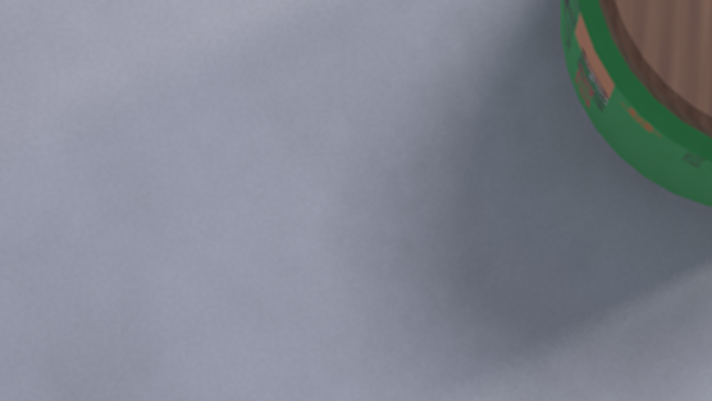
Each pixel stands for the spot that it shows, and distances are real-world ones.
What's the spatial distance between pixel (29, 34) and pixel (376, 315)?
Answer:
about 10.1 cm
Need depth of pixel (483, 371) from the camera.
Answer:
about 72.1 cm
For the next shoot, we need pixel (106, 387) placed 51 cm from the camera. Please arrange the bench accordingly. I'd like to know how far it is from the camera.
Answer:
about 72.4 cm
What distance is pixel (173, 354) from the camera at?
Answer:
about 72.4 cm
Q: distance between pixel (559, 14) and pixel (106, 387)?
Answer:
about 13.2 cm
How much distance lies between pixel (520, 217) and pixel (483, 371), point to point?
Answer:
about 3.5 cm
